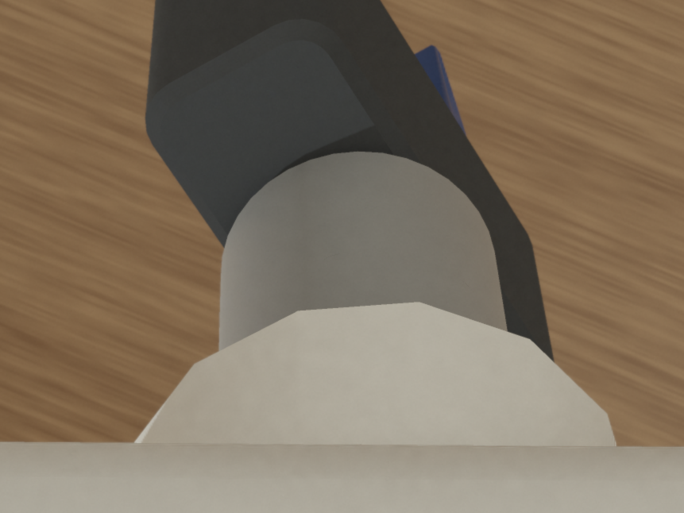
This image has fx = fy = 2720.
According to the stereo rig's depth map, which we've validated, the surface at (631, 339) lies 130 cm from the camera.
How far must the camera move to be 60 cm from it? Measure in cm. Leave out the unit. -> 70
